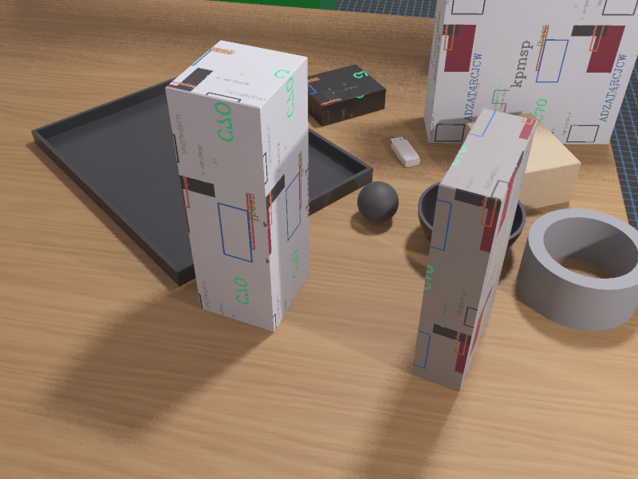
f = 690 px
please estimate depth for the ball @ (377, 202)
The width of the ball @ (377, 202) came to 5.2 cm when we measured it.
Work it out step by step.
Physical size = 5.2 cm (from the question)
Edges: (357, 201), (398, 201)
Apparent size = 398 - 357 = 41 px
Depth = focal length · physical size / apparent size = 690 · 5.2 / 41 = 87.5 cm
